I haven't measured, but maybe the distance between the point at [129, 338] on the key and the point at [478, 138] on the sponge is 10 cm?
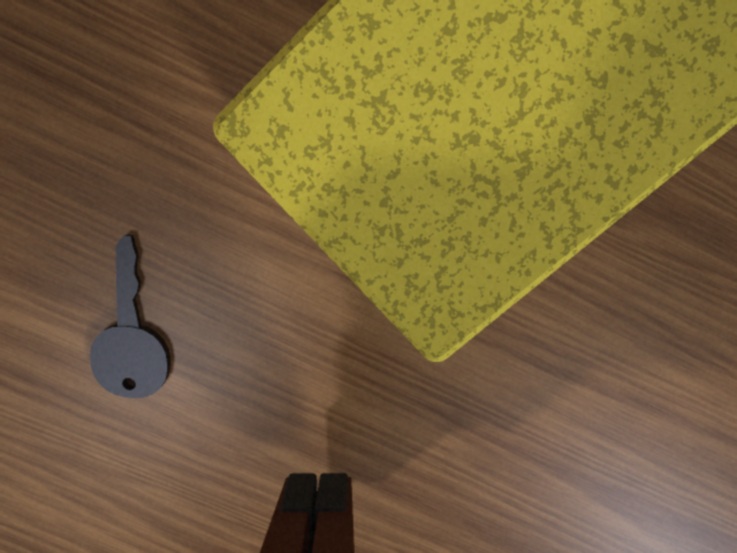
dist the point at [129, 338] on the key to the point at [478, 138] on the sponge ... 11 cm
